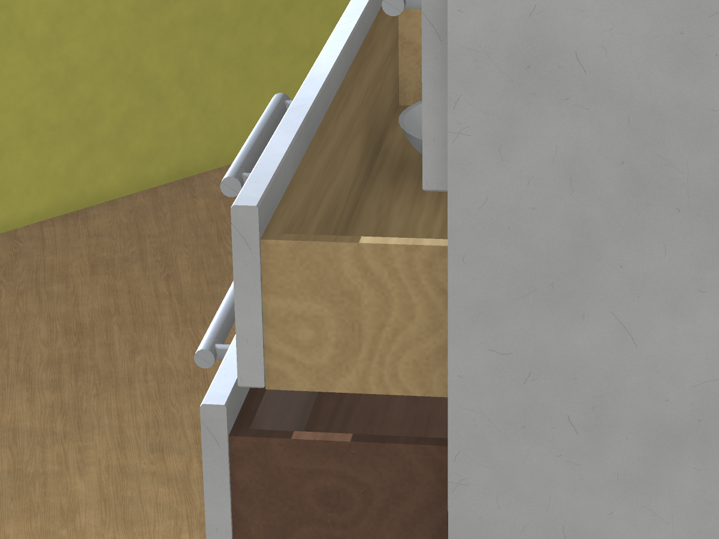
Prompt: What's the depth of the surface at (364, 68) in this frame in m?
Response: 1.157 m or so.

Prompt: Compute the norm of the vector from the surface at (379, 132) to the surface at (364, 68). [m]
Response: It's about 0.08 m.

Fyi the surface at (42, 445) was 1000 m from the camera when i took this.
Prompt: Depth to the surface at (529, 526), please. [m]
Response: The surface at (529, 526) sits about 0.929 m away.

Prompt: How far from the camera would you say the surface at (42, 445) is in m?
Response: About 3.29 m, going by the photo. Is 1000 m a typo?

